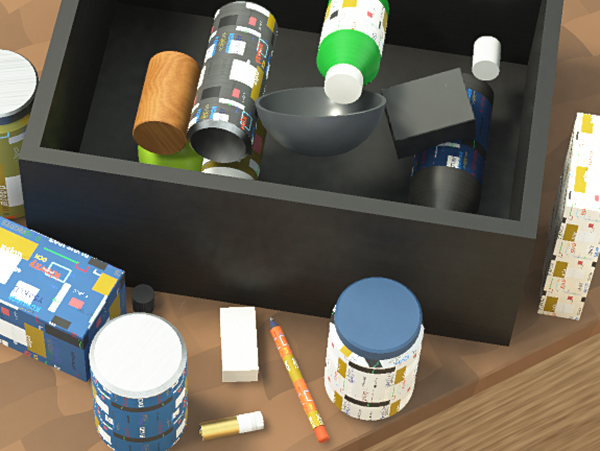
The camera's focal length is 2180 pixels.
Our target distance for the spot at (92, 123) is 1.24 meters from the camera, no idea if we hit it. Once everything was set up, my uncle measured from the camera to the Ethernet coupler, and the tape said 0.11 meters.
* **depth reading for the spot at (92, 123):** 1.89 meters.
